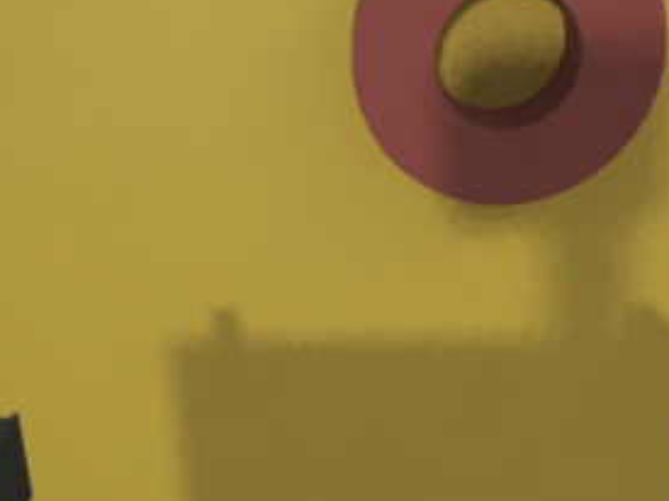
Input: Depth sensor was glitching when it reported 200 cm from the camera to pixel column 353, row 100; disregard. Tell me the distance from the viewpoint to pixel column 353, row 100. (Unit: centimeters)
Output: 22.1
